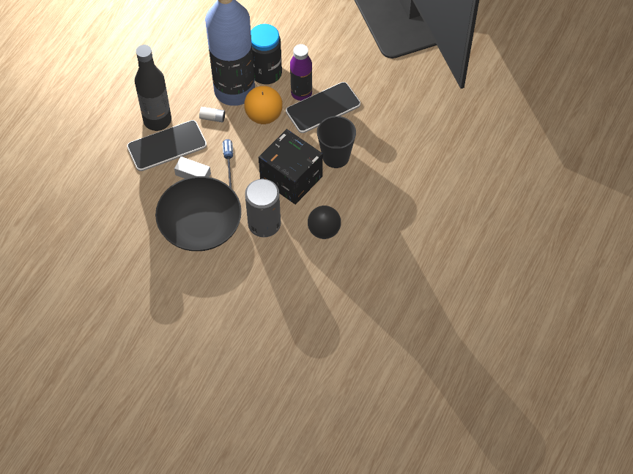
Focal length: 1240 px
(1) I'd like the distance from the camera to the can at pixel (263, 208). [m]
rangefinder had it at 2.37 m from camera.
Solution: That's 2.37 m.
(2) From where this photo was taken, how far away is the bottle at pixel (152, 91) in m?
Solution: 2.48 m from the camera.
